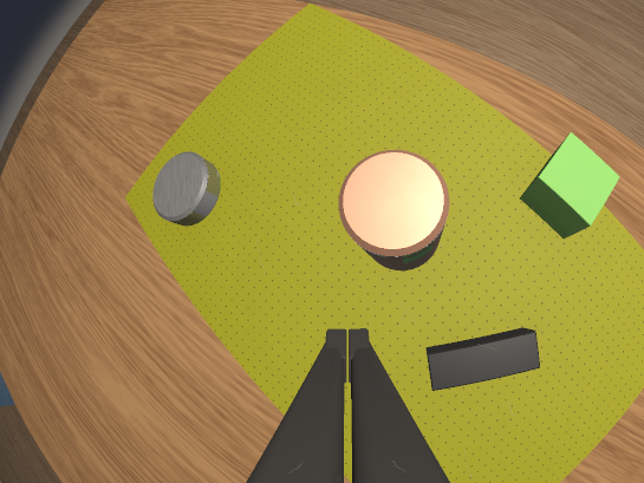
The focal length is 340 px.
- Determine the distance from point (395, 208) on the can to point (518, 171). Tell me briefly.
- Straight-line distance, point (395, 208) on the can to point (518, 171): 17.7 cm.
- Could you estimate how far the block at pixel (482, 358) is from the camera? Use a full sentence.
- The distance from the camera to the block at pixel (482, 358) is 23.9 cm.
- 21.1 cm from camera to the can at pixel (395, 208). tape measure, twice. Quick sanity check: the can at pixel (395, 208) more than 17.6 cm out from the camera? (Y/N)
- Y
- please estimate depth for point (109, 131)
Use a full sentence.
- Point (109, 131) has a depth from the camera of 48.2 cm.
